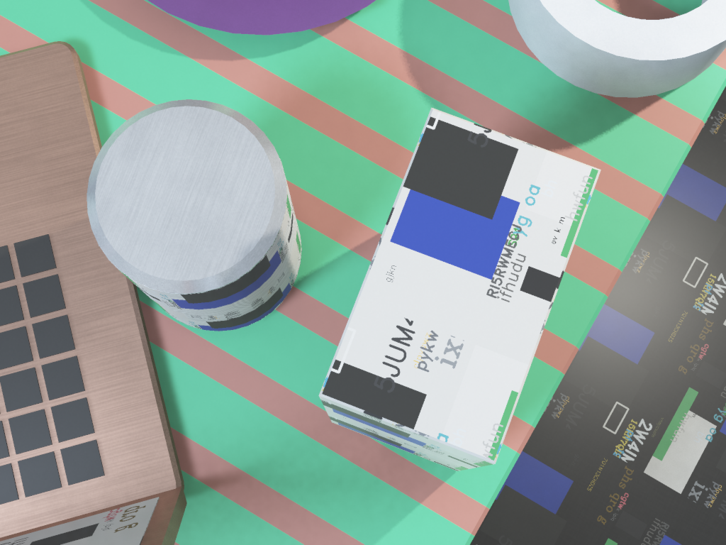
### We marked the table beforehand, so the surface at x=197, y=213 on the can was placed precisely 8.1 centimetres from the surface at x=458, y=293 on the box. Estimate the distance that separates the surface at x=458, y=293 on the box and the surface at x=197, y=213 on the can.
8.1 centimetres

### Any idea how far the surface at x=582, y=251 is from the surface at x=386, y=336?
14.2 centimetres

